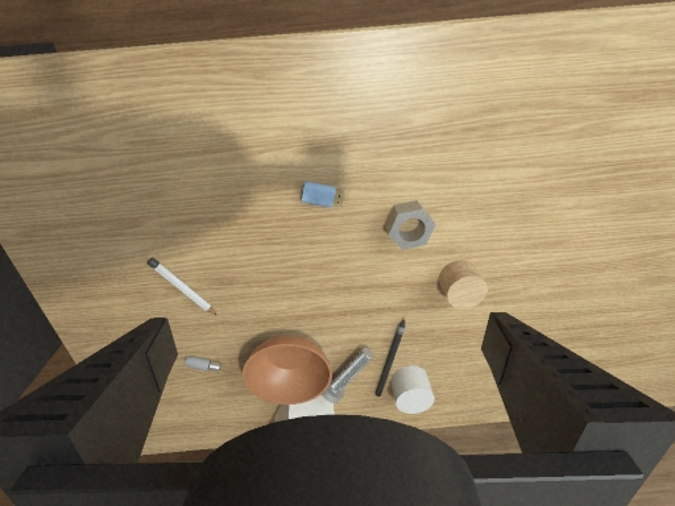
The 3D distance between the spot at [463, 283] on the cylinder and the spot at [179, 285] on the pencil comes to 28.5 centimeters.
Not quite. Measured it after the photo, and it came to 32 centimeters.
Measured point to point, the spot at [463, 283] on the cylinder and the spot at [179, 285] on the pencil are 32 centimeters apart.
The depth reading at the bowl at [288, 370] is 51.6 centimeters.
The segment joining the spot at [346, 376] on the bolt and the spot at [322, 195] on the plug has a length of 25.6 centimeters.
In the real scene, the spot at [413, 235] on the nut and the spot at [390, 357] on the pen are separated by 19 centimeters, point to point.
